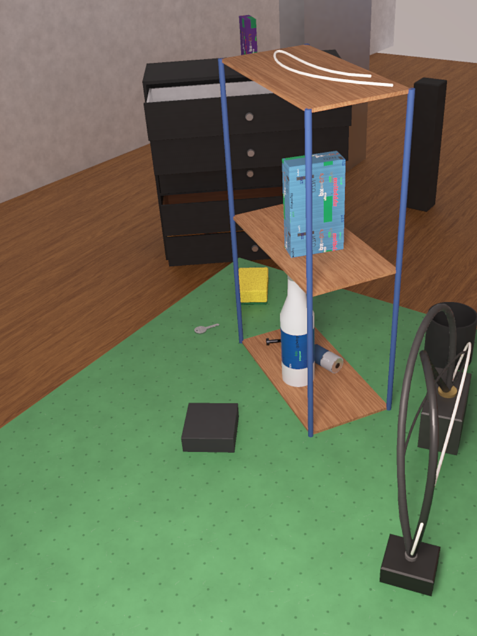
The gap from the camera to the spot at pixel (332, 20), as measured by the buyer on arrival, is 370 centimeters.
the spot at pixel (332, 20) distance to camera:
370 centimeters
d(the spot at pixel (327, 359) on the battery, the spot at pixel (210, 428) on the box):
30.6 centimeters
